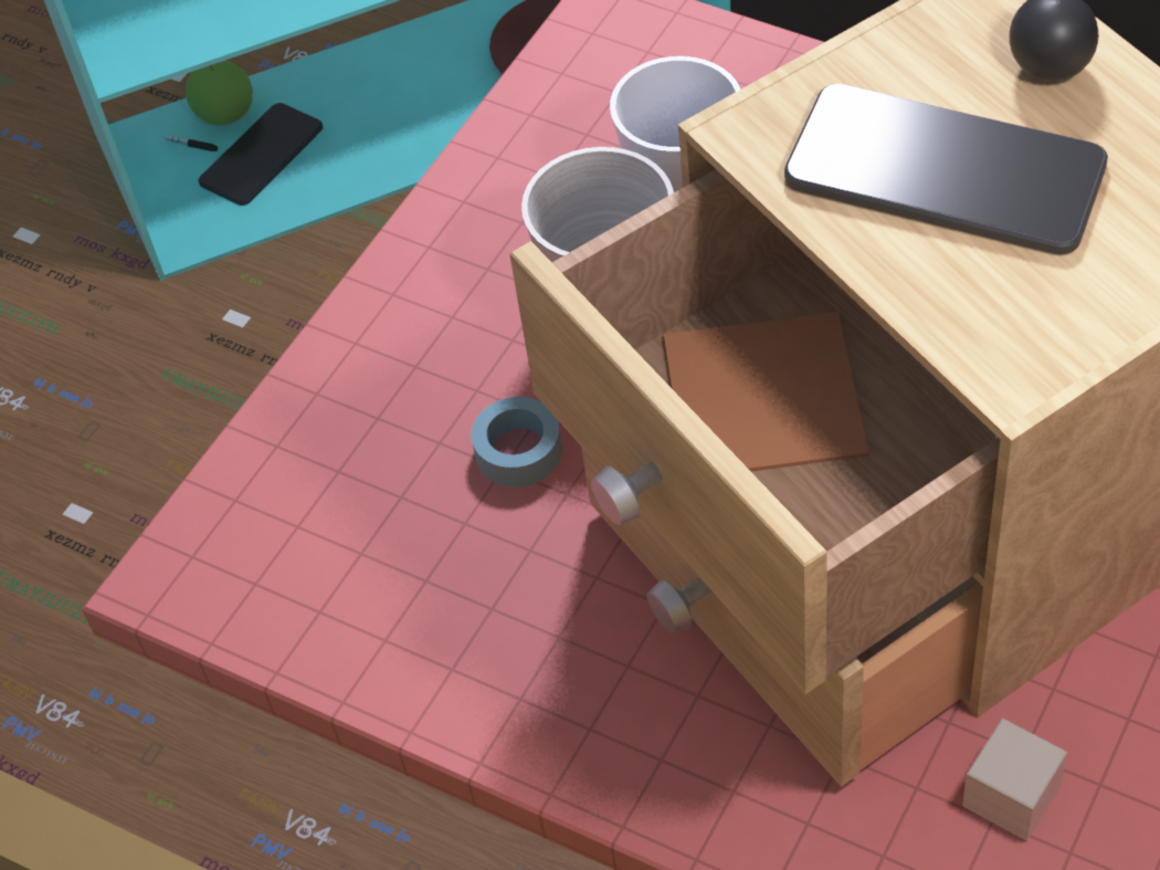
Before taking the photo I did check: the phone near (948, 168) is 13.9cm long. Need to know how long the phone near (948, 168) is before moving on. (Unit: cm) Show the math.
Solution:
Physical size ≈ 13.9 cm (as stated)
No estimate is needed, so the answer is 13.9 cm.
